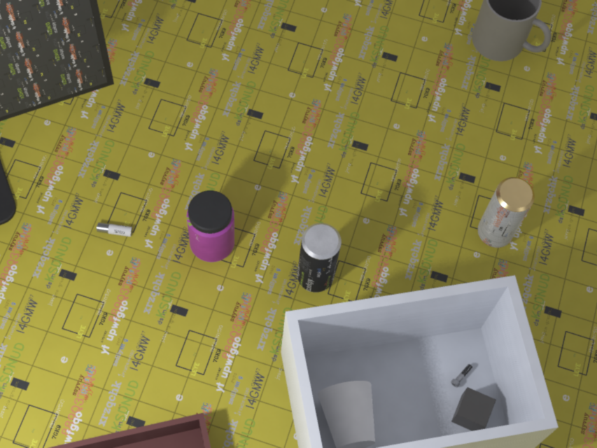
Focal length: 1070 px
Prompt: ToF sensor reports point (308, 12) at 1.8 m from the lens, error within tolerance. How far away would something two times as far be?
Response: 3.6 m.

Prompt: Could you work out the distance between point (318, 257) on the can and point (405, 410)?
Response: Approximately 0.26 m.

